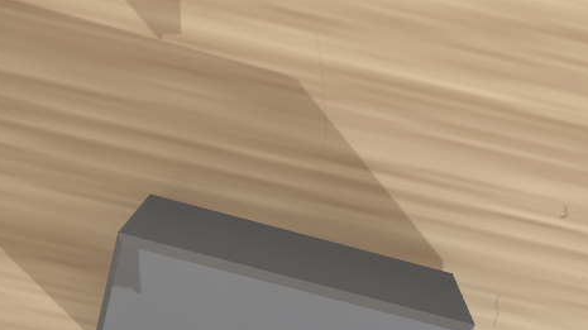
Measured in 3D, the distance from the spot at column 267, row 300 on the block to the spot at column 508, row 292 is 0.053 metres.
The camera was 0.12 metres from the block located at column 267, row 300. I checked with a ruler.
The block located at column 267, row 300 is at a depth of 0.12 metres.
